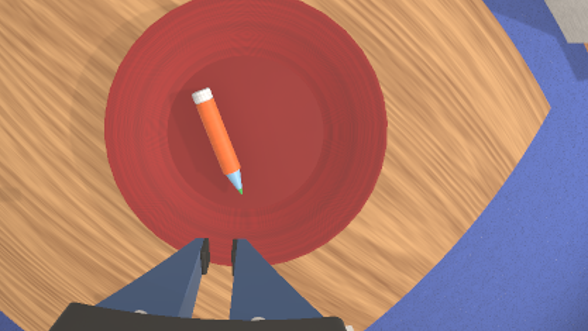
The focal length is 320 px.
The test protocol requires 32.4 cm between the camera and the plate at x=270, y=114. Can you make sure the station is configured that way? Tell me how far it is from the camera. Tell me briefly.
The camera is 23.7 cm from the plate at x=270, y=114.
